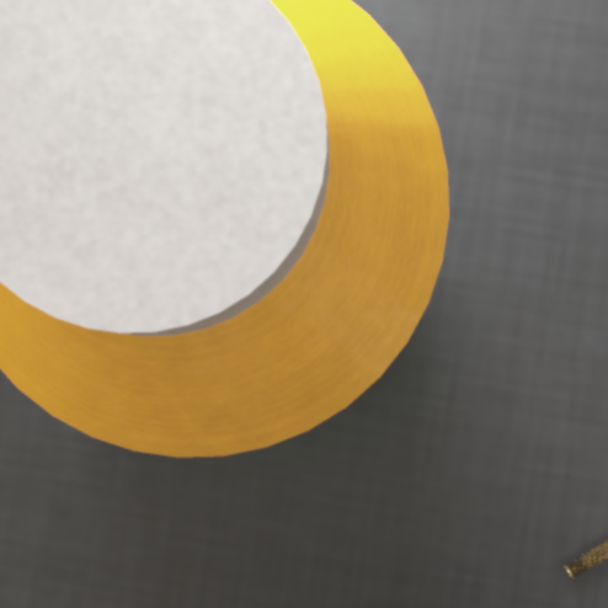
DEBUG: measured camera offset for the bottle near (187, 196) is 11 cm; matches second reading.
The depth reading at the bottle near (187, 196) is 11 cm.
